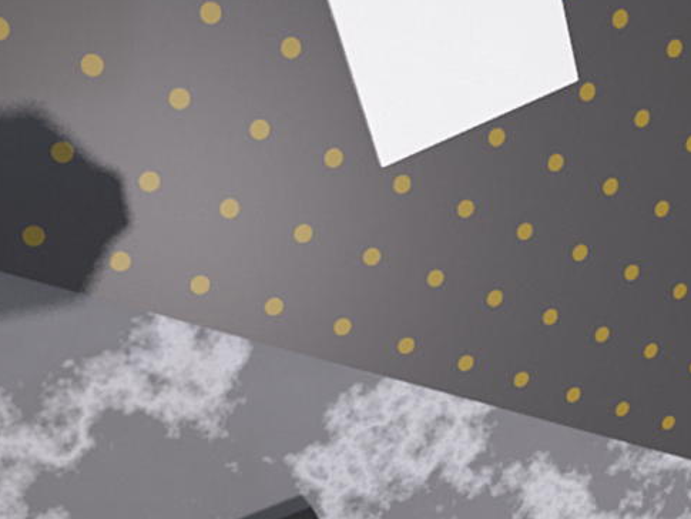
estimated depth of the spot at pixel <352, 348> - 26.5 centimeters.
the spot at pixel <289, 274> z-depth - 25.1 centimeters.
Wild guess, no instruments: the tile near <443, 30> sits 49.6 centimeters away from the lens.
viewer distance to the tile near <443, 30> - 24.3 centimeters.
